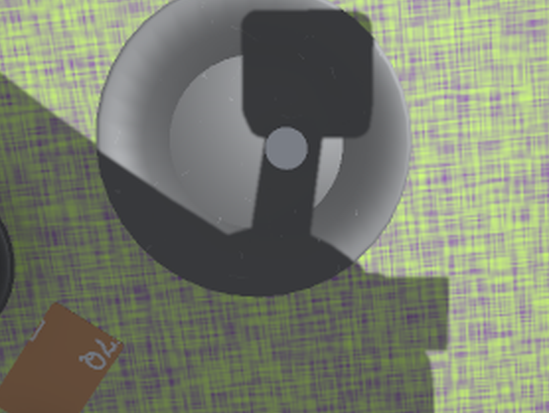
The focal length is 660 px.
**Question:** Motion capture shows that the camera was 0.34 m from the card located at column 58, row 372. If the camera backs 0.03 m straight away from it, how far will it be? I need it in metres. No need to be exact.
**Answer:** 0.37 m

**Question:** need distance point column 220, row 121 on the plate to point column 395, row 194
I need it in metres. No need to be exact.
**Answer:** approximately 0.09 m

